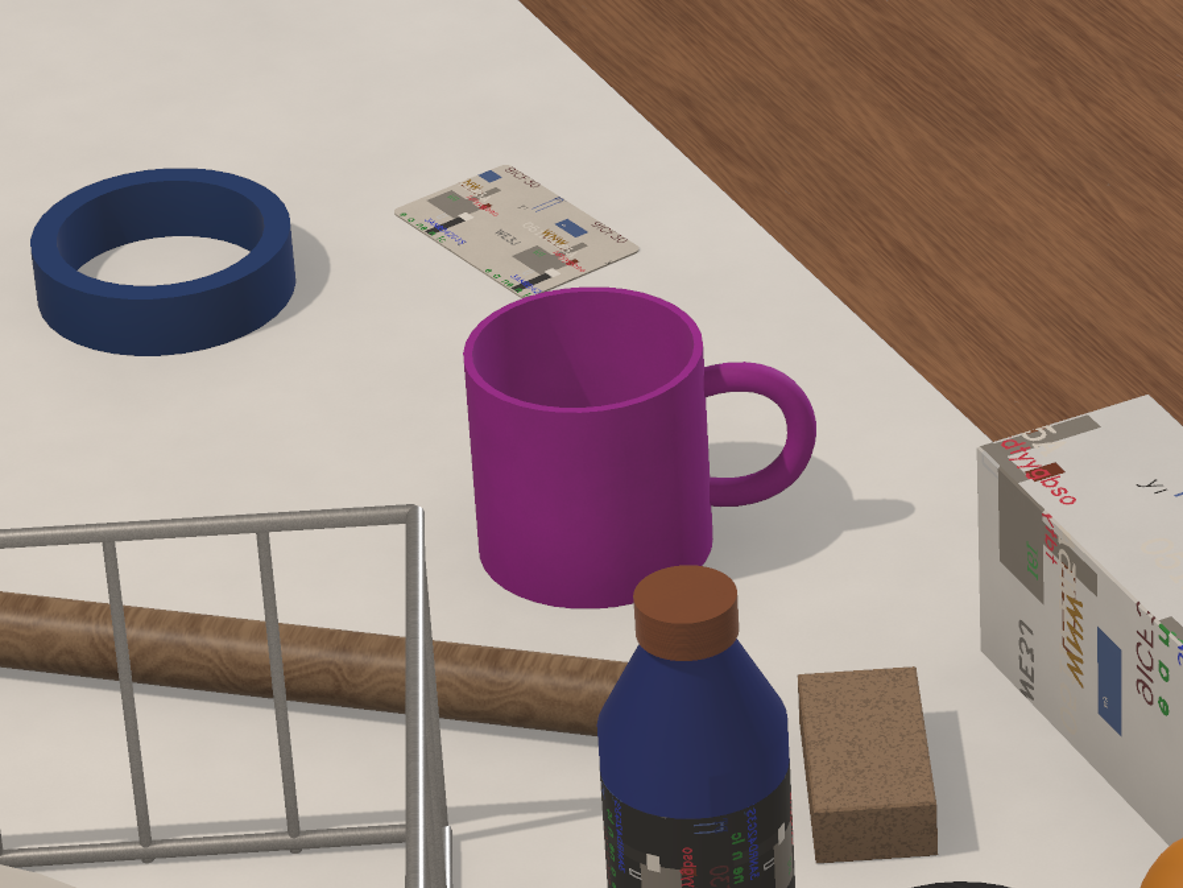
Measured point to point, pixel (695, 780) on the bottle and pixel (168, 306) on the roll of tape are 0.46 m apart.
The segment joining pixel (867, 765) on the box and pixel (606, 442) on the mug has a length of 0.16 m.
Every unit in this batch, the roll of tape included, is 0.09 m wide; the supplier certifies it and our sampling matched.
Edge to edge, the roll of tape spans 0.09 m.
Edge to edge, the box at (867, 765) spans 0.04 m.
